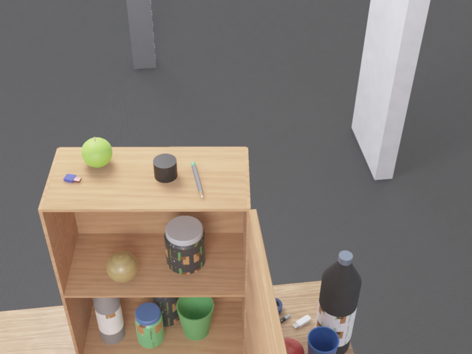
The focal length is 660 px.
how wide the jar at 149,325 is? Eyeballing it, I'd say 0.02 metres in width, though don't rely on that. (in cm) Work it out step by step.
Distance from the camera ≈ 153.5 cm
Edge pixels: (136, 327), (163, 323)
Size in pixels = √((163 − 136)² + (327 − 323)²) = 27 px
Actual size = distance from the camera × size in pixels / focal length = 153.5 × 27 / 660 = 6.3 cm
